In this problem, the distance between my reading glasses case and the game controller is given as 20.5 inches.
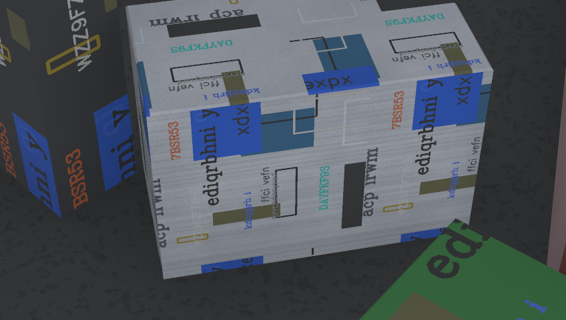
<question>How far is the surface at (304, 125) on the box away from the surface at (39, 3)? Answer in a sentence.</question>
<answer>Taking depth into account, the surface at (304, 125) on the box and the surface at (39, 3) are 3.8 inches apart.</answer>
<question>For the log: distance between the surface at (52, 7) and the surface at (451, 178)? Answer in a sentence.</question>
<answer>Between the surface at (52, 7) and the surface at (451, 178), the distance is 6.1 inches.</answer>
